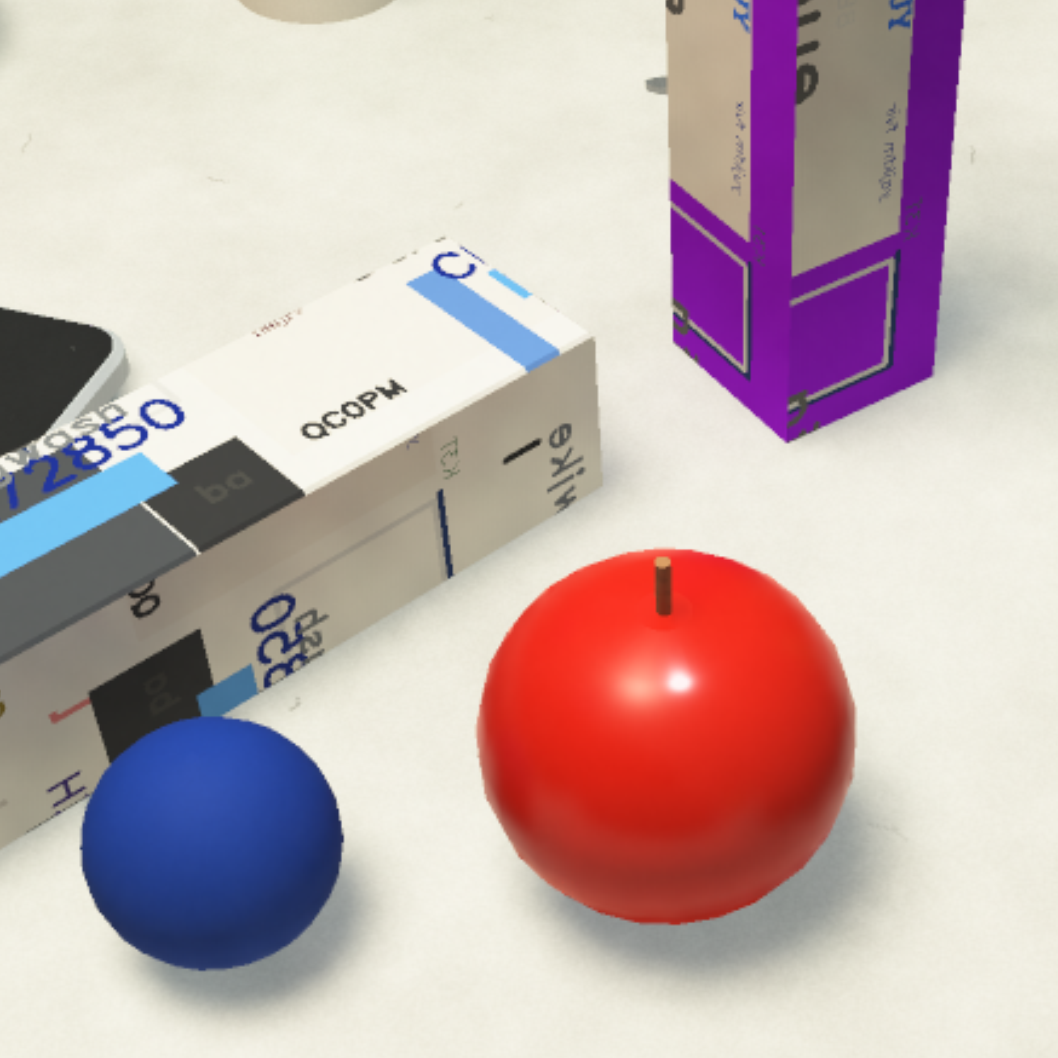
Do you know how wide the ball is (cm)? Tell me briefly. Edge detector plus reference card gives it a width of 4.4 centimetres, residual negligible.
No need to estimate: it's 4.4cm.
